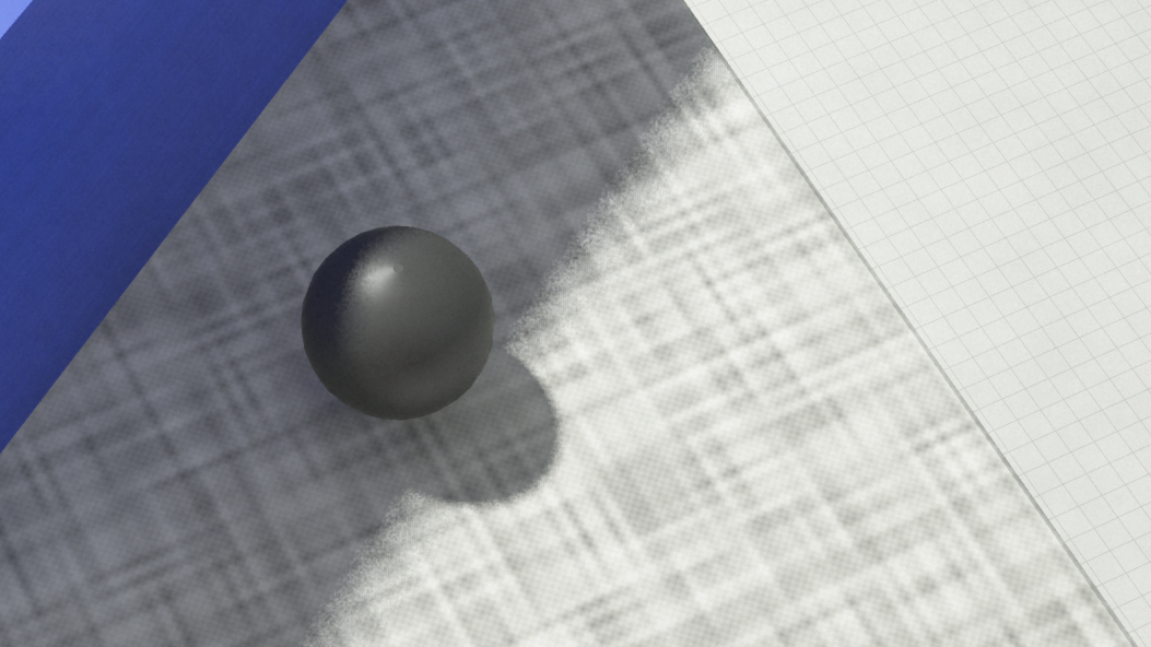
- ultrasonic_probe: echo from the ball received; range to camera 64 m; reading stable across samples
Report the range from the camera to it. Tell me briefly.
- Roughly 63.7 centimetres. The 64 m figure must have the wrong number or unit.
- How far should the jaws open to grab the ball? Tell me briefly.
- The ball: about 4 centimetres.
